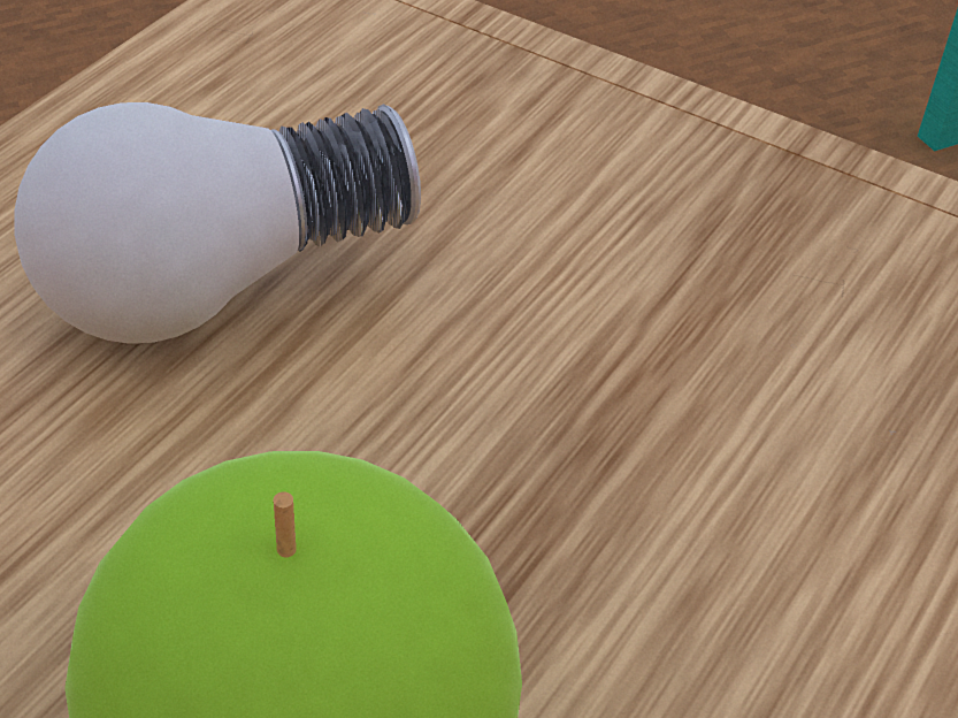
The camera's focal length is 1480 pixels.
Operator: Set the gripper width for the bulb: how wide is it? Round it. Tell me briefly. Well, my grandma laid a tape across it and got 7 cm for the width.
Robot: 7 cm wide.
